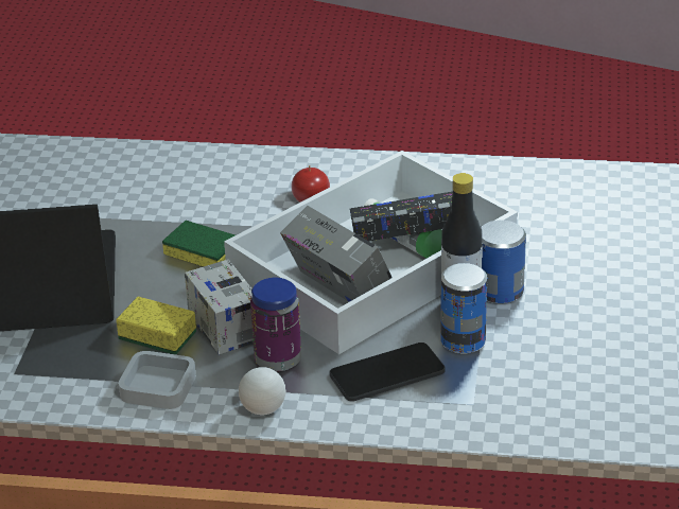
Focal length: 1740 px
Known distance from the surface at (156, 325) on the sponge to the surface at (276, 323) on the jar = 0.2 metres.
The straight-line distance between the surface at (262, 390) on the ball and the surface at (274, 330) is 0.11 metres.
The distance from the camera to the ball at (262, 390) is 2.36 metres.
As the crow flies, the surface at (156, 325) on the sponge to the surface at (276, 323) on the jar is 0.2 metres.
